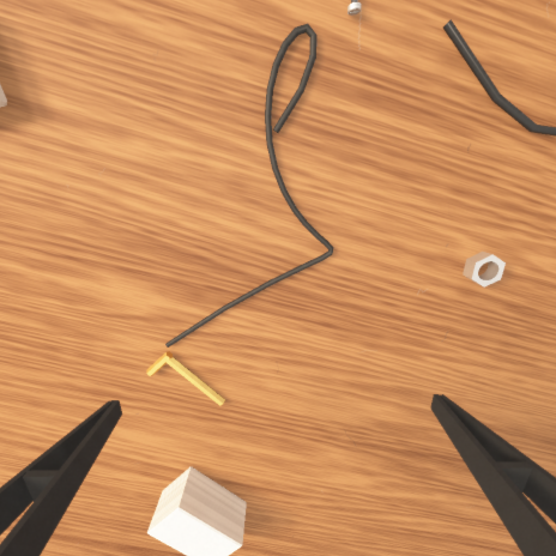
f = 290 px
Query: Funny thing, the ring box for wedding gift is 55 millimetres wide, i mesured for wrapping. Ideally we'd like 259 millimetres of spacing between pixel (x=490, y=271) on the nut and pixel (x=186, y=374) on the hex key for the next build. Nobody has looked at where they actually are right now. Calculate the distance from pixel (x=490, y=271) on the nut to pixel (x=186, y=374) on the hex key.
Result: 191 millimetres
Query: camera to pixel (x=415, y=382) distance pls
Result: 192 millimetres
